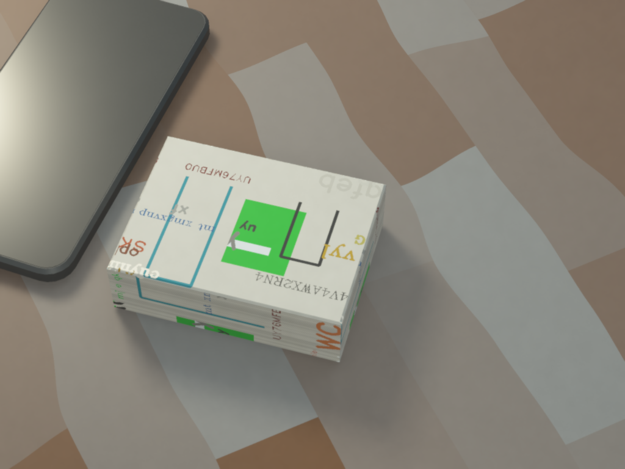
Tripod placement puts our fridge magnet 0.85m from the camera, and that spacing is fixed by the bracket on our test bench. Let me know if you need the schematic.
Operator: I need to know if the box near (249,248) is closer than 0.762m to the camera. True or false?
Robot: true
